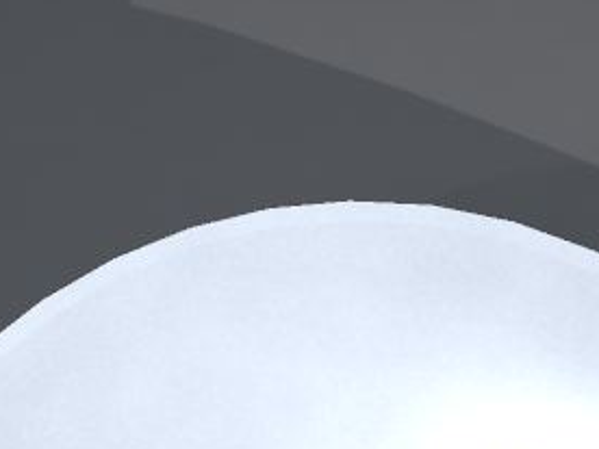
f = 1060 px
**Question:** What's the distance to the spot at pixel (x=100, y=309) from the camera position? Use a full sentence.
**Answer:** Measured from the camera, the spot at pixel (x=100, y=309) is 13.9 centimeters away.

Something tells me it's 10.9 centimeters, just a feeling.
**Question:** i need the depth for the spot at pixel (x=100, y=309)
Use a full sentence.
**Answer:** In camera coordinates, the spot at pixel (x=100, y=309) has a depth of 13.9 centimeters.

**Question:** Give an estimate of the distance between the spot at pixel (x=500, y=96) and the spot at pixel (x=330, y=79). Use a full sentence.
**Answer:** The straight-line distance between the spot at pixel (x=500, y=96) and the spot at pixel (x=330, y=79) is 3.1 centimeters.

